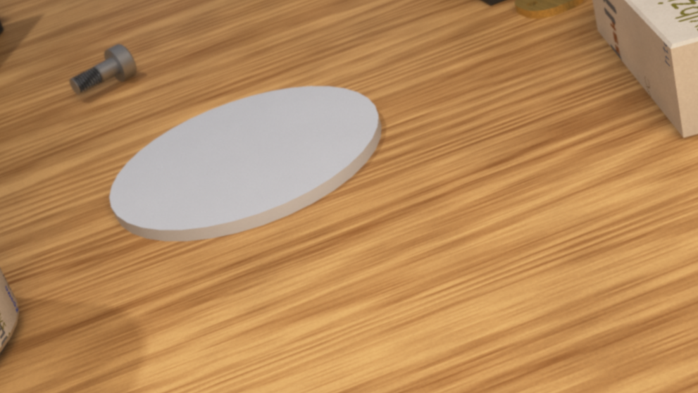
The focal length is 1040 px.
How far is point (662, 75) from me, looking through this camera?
0.28m
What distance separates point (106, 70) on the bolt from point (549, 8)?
0.185m
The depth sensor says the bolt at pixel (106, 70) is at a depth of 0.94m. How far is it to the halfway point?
0.47m
